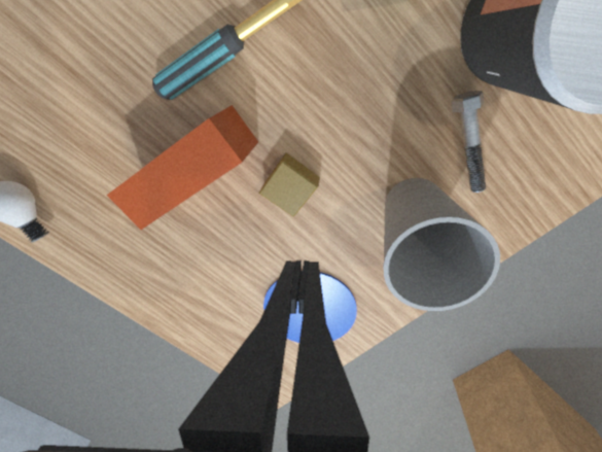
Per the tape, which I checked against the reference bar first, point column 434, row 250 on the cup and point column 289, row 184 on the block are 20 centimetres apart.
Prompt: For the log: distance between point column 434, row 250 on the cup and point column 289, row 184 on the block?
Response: 20 centimetres

